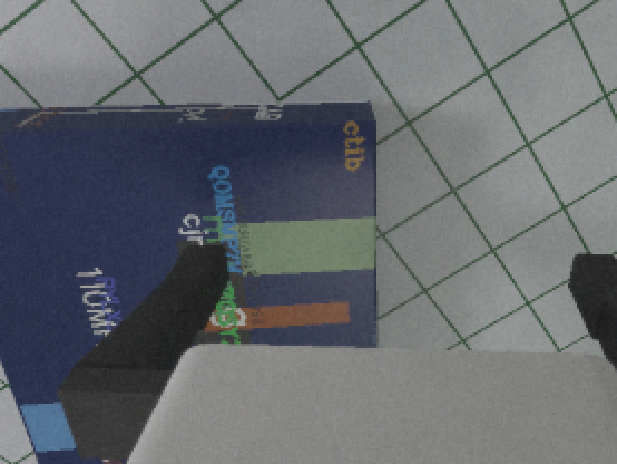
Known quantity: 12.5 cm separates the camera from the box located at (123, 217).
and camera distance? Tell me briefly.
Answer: Depth: 12.5 cm.
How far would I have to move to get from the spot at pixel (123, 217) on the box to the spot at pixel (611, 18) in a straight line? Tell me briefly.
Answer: 11.9 cm
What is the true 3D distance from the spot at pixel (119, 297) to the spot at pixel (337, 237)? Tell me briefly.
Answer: Straight line: 5.2 cm.
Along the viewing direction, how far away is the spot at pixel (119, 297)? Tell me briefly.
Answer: Depth: 13.5 cm.
